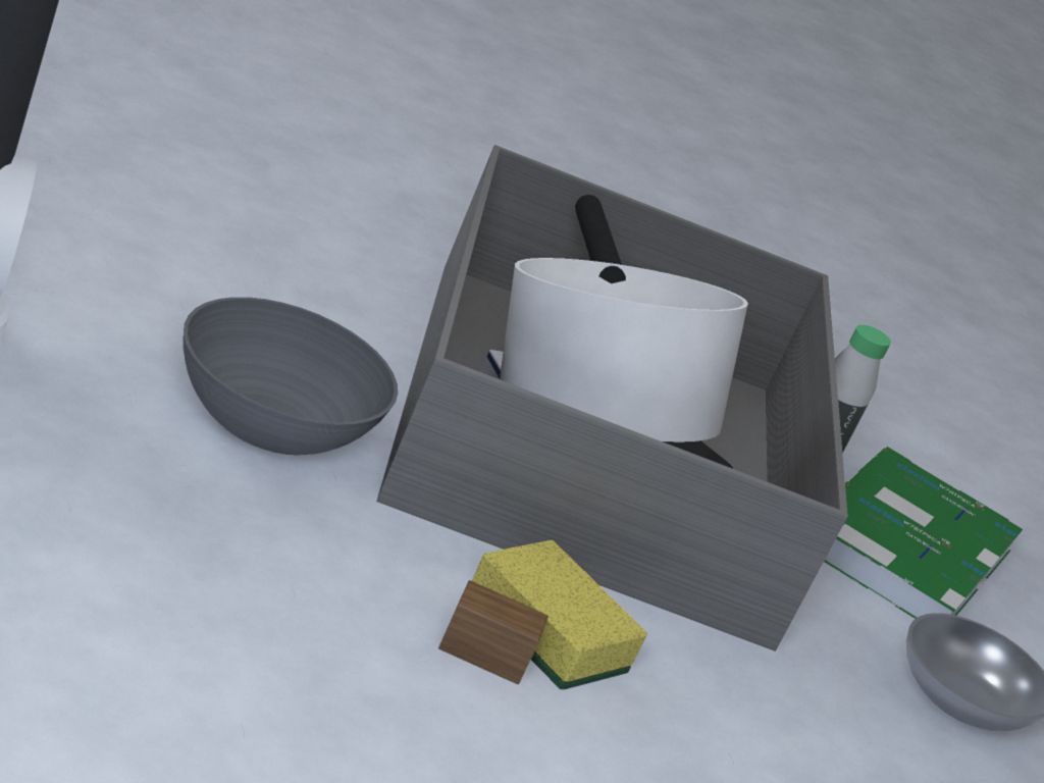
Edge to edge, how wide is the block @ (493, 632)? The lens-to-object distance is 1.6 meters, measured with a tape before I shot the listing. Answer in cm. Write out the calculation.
Distance = 160.0 cm (your figure)
Opposite edges: (454, 614), (535, 650)
Apparent size = sqrt((535 - 454)**2 + (650 - 614)**2) = 89 px
Focal length ~ 2250 px
Actual size = distance * apparent size / focal length = 160.0 * 89 / 2250 = 6.3 cm
